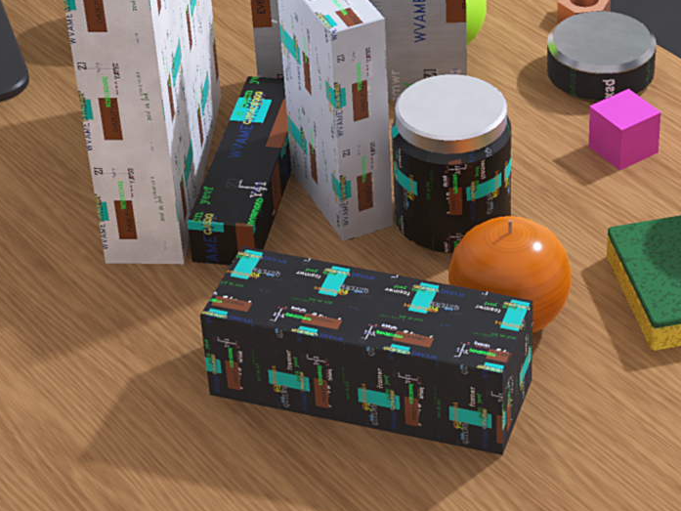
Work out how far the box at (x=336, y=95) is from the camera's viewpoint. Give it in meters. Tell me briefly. Depth: 1.28 metres.
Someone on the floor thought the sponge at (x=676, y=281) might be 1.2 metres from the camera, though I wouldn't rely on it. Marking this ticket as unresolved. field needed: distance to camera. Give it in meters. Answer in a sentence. It's 1.29 metres away.
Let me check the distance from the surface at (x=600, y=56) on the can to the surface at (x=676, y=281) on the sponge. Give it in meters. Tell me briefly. 0.26 metres
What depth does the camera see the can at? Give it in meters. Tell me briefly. 1.48 metres or so.
